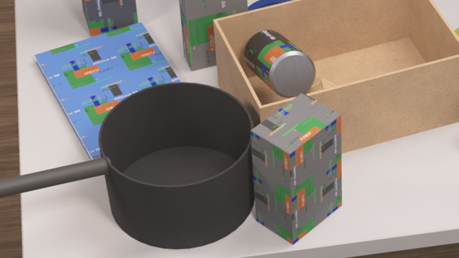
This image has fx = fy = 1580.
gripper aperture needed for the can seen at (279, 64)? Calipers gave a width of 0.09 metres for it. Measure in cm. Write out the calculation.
True size ≈ 9.0 cm (from the question)
No estimate is needed, so the answer is 9.0 cm.
